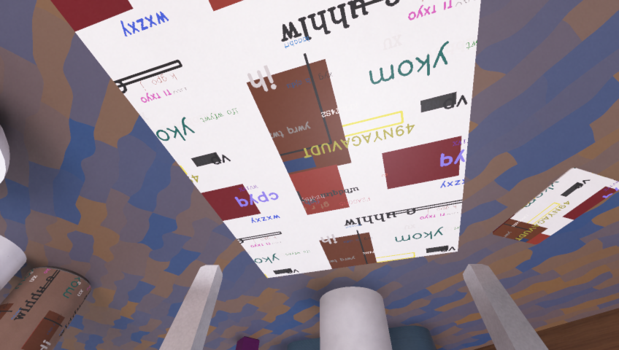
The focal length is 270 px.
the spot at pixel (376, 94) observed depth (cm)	17
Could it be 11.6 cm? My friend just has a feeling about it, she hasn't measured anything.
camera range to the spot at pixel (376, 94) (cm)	17
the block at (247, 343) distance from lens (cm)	44
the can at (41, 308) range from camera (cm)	28.1
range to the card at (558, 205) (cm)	23.1
